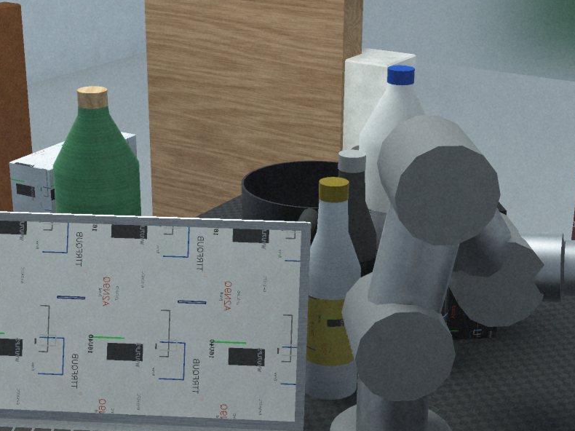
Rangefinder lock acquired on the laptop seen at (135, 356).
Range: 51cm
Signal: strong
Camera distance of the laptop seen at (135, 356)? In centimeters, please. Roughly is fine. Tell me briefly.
51cm, going by the figure you gave.

